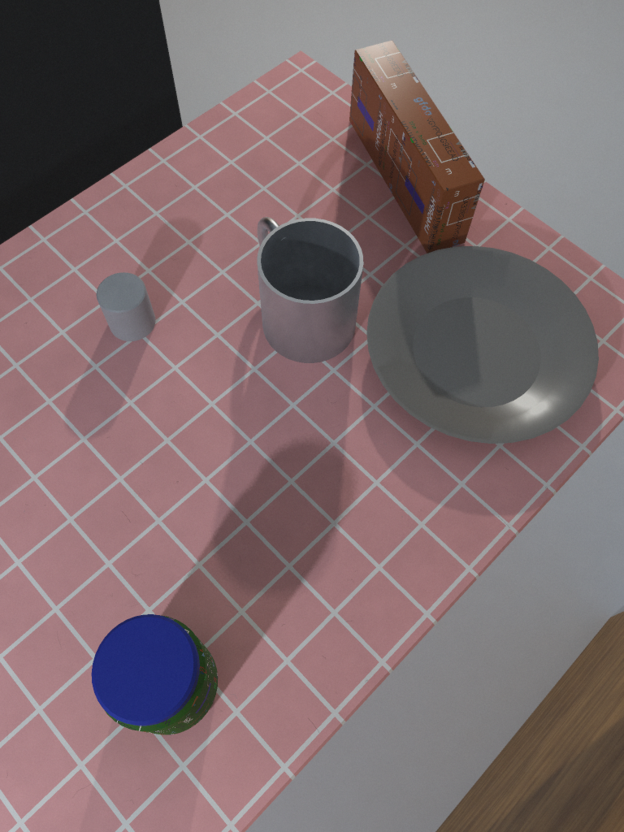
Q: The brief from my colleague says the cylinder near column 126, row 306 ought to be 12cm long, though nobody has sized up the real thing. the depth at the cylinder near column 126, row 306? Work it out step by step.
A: True size ≈ 6.0 cm
Edge pixels: (113, 275), (141, 339)
Size in the image = sqrt((141 - 113)^2 + (339 - 275)^2) = 70 px
Focal length ≈ 710 px
Distance = focal length * true size / size in the image = 710 * 6.0 / 70 = 60.9 cm
